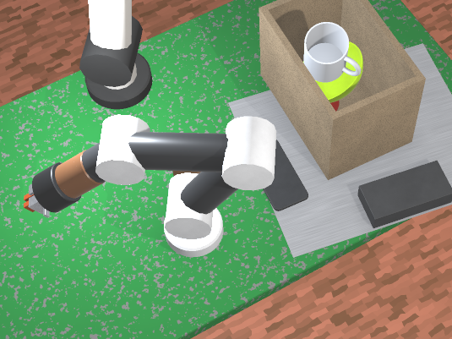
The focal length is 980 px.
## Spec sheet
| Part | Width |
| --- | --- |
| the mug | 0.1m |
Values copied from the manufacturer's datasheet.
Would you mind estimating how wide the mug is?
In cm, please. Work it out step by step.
True span = 10.0 cm (from the question)
There's nothing to calculate: the width is 10.0 cm.
